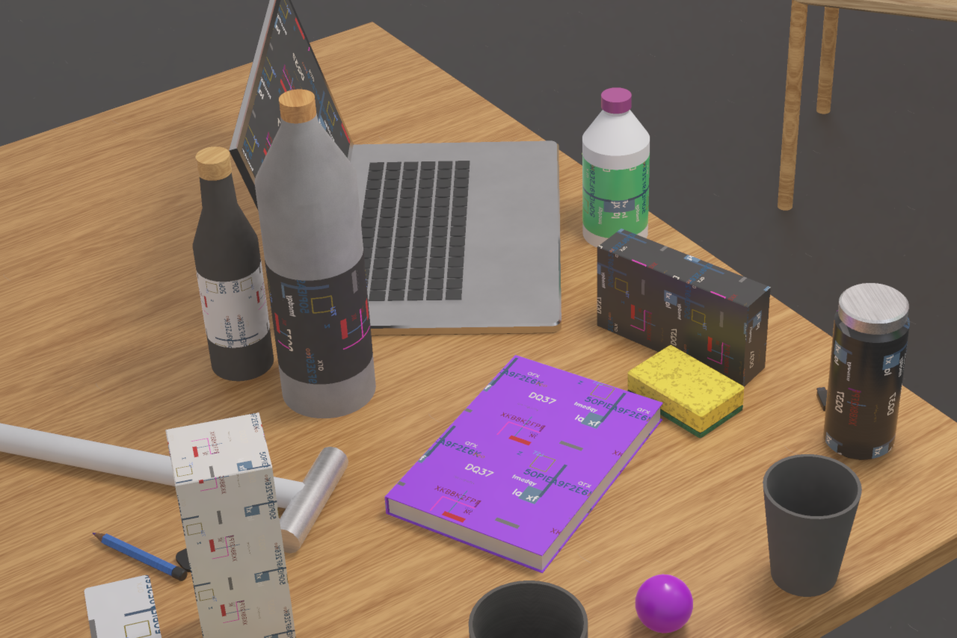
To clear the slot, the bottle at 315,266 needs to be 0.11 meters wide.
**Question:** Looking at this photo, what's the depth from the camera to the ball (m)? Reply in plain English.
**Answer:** Along the camera's viewing axis, the ball is 1.4 meters out.

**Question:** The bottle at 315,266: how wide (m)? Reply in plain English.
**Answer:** The span of the bottle at 315,266 from edge to edge is 0.09 meters.

